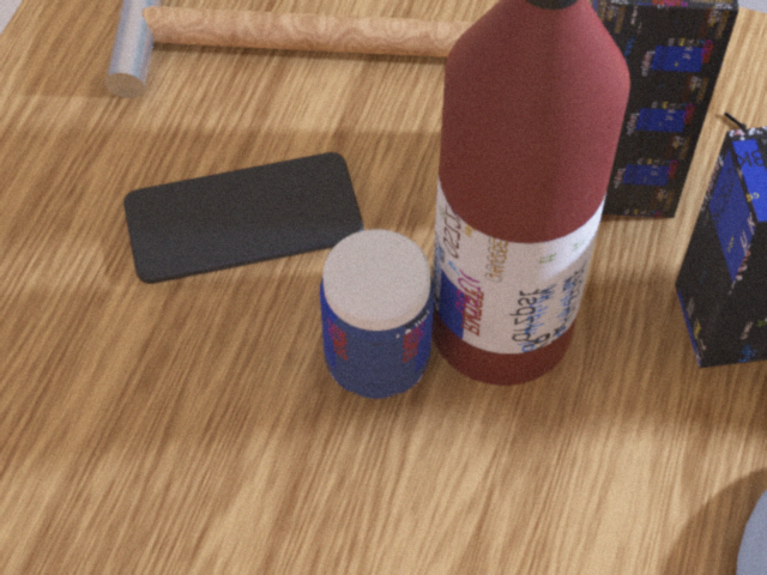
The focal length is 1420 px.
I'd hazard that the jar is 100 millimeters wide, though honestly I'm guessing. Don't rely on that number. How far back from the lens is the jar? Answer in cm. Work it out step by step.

Real size ~ 6.1 cm
Opposite edges: (321, 313), (432, 313)
Size in the image = 432 - 321 = 111 px
Depth = focal length * real size / size in the image = 1420 * 6.1 / 111 = 78.0 cm
